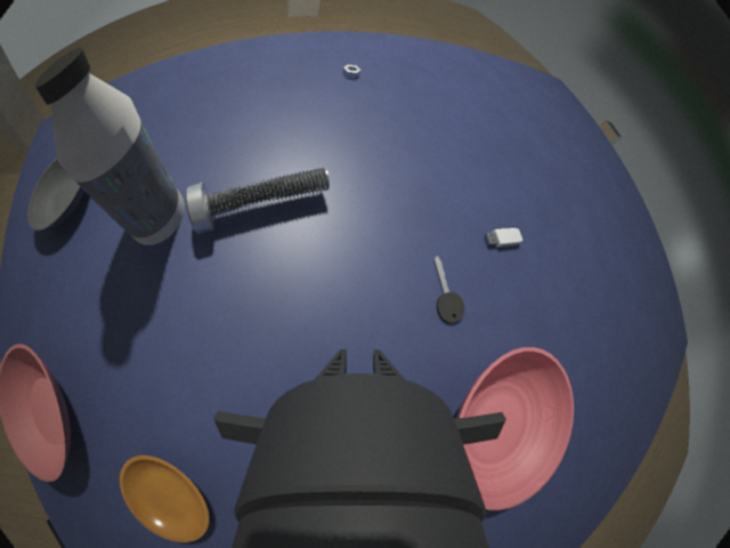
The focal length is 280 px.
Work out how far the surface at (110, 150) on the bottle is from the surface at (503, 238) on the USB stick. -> That's roughly 31.8 centimeters.
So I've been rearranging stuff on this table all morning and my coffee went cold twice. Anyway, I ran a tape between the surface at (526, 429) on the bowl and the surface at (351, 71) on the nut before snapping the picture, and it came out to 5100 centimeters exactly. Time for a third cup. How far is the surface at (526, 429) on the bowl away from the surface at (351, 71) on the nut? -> About 44.2 centimeters, going by the photo. Is 5100 centimeters a typo?
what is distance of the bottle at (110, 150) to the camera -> The depth is 9.1 centimeters.
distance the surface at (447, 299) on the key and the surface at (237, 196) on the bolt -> Around 18.4 centimeters.
